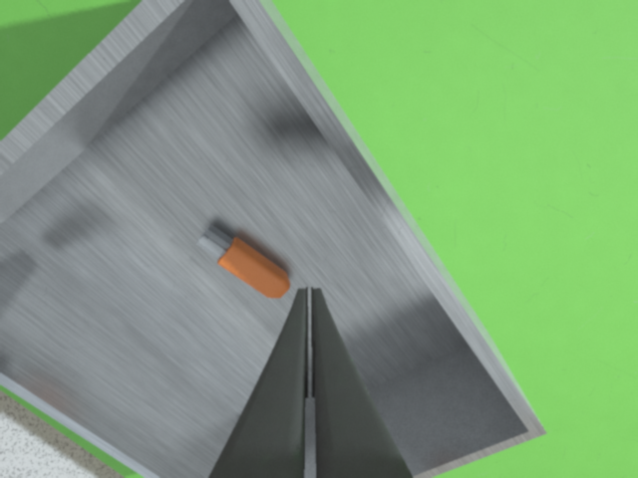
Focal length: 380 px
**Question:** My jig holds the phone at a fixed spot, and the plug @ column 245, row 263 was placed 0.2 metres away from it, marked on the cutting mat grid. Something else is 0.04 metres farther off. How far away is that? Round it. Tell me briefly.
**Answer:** That comes to 0.24 metres.

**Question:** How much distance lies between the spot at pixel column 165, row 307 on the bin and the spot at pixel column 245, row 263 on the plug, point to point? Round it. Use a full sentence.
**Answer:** From the spot at pixel column 165, row 307 on the bin to the spot at pixel column 245, row 263 on the plug it is 0.07 metres.

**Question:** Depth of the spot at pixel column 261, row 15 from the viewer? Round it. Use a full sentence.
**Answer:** The depth at the spot at pixel column 261, row 15 is 0.1 metres.

